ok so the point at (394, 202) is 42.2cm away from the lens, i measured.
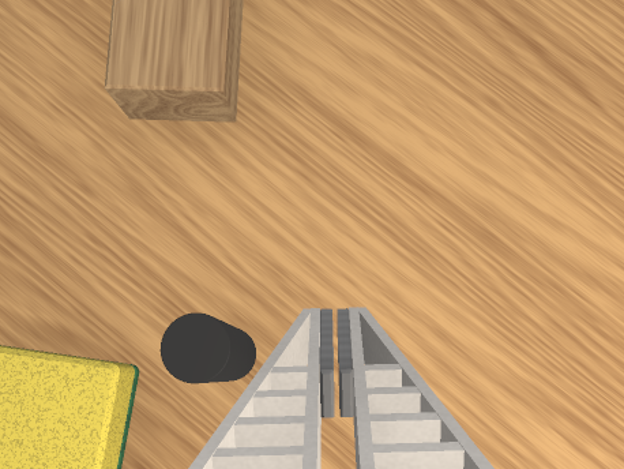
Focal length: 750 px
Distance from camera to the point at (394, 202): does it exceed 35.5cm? Yes.
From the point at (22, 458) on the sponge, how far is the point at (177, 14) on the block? ~23.5cm.
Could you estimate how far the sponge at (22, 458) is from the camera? ~36.3cm.
